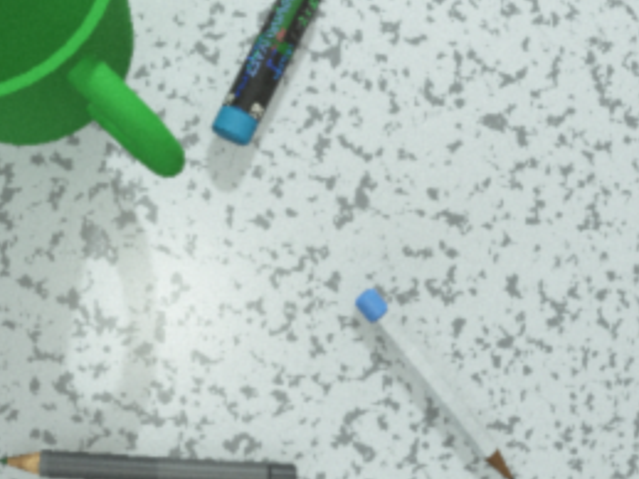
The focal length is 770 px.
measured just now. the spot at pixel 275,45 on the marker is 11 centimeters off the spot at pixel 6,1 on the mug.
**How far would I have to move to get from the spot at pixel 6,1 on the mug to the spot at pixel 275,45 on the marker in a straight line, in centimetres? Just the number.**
11

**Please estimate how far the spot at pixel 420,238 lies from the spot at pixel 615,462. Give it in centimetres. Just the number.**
14.3

